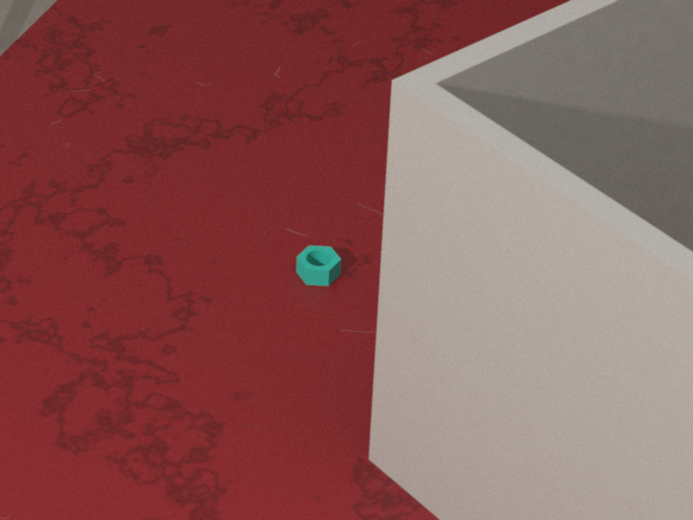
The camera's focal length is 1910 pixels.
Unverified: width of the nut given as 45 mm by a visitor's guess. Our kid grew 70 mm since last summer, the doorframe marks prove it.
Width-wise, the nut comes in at 18 mm.
